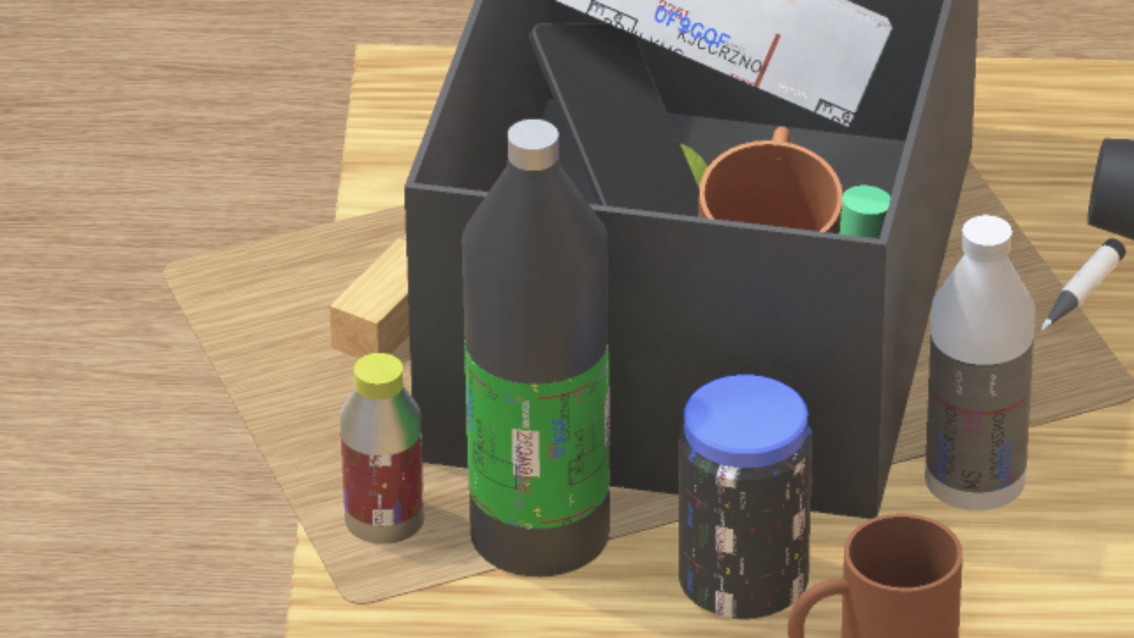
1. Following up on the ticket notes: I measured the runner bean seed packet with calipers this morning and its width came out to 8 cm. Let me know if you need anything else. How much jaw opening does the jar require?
8 cm wide.
